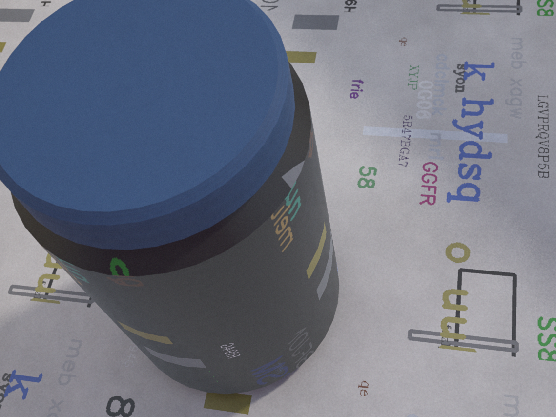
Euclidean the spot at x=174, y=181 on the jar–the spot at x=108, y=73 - 0.035 m.
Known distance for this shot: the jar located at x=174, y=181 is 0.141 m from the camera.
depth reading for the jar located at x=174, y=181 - 0.141 m.
